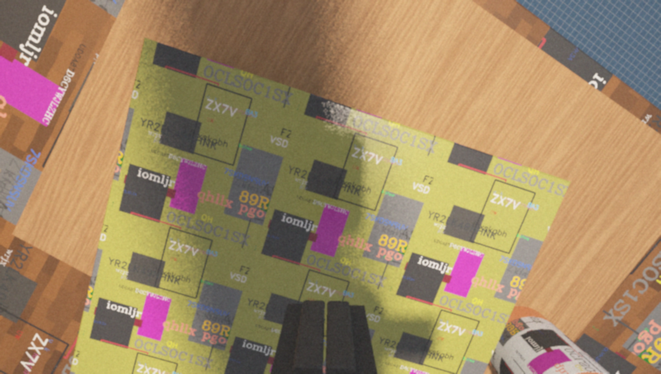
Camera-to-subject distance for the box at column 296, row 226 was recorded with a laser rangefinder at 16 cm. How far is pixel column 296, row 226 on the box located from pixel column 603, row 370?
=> 17.4 cm
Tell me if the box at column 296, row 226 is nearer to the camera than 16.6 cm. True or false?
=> true
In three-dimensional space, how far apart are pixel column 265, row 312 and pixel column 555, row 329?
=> 17.6 cm
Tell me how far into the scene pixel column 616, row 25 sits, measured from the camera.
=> 98.8 cm
